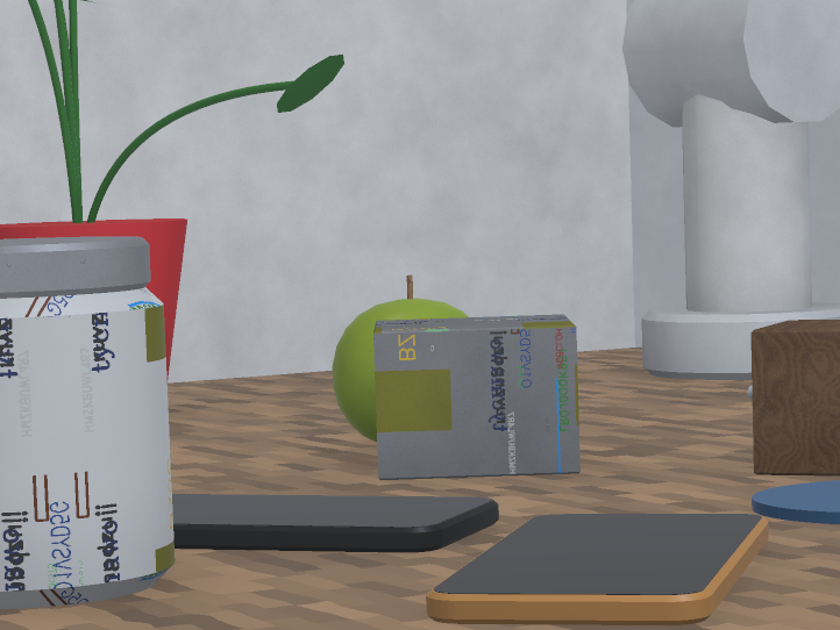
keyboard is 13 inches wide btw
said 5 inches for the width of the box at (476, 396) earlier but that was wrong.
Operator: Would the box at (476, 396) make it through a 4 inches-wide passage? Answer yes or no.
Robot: yes
